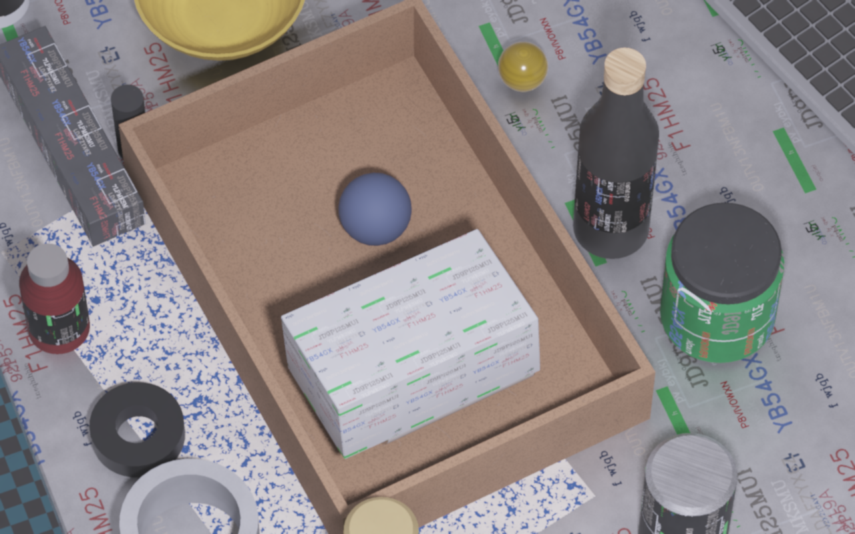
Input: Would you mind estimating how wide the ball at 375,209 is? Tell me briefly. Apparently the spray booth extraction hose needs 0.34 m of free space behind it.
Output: 0.06 m wide.
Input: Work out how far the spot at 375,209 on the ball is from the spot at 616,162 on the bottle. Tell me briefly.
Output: Somewhere around 0.2 m.
